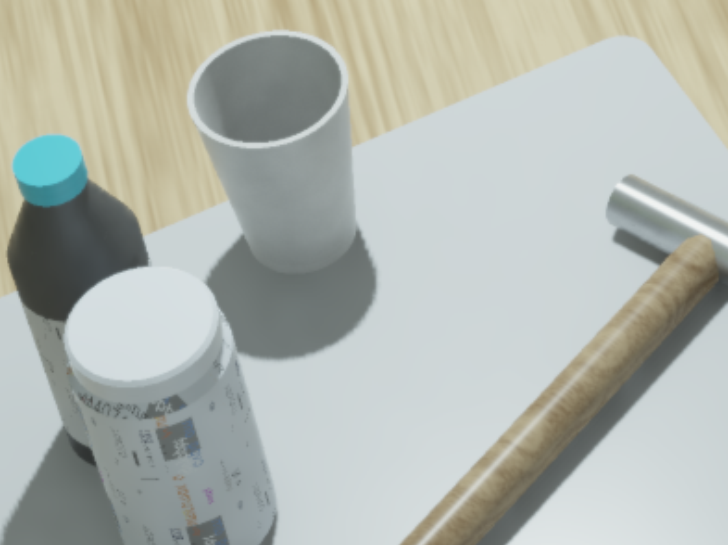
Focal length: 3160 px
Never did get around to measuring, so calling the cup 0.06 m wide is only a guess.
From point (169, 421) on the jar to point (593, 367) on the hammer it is 0.21 m.
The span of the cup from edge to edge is 0.07 m.
